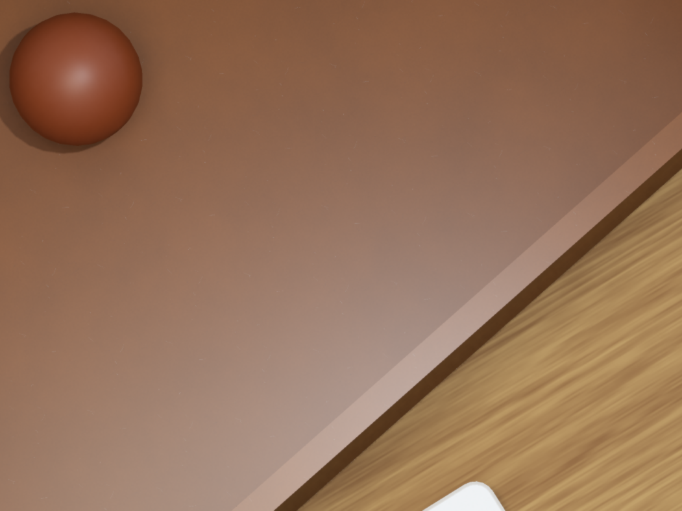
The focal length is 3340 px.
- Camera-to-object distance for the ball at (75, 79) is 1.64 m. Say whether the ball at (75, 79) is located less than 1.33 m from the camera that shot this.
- no
